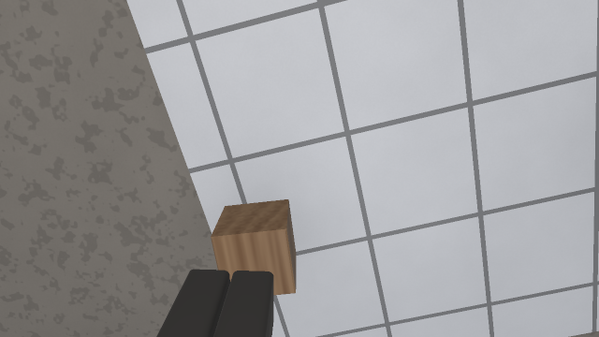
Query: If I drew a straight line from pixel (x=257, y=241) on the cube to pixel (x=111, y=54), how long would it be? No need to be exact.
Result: 11 cm
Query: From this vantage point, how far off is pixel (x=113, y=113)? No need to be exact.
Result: 17 cm
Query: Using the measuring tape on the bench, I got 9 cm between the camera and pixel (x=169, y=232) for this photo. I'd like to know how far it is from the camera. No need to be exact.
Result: 9 cm
